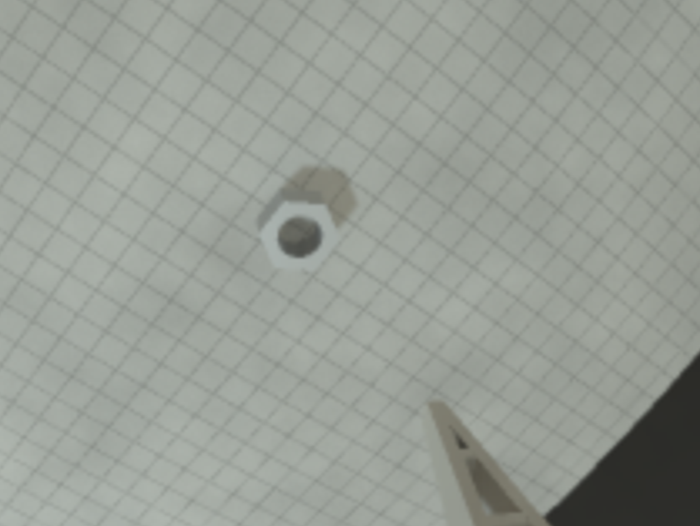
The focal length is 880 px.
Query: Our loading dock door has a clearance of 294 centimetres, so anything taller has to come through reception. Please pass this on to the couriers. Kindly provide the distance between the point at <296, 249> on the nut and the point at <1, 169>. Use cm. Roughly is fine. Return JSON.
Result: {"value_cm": 11}
